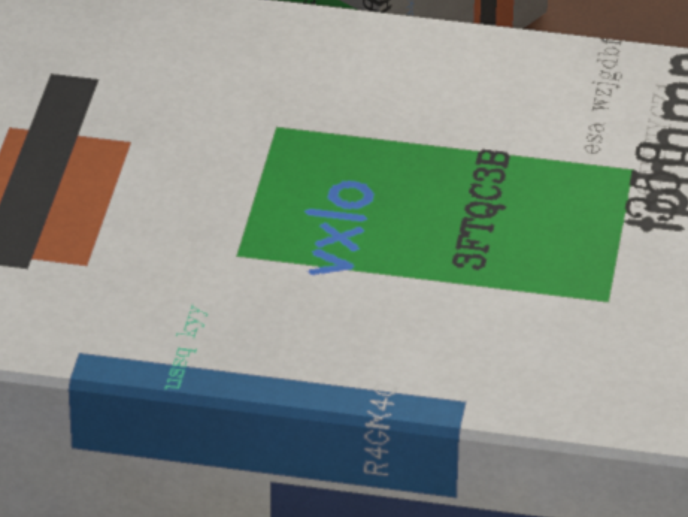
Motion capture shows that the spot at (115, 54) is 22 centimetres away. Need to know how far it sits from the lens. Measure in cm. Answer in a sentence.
The answer is 22 centimetres.

